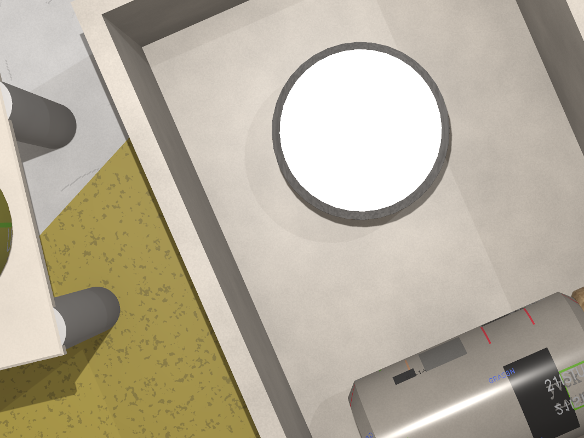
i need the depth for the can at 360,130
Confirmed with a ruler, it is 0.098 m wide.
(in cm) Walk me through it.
Real size = 9.8 cm (given)
Endpoints: (281, 170), (439, 91)
Size in the image = √((439 - 281)² + (170 - 91)²) = 177 px
Focal length ≈ 1440 px
Depth = focal length × real size / size in the image = 1440 × 9.8 / 177 = 79.7 cm
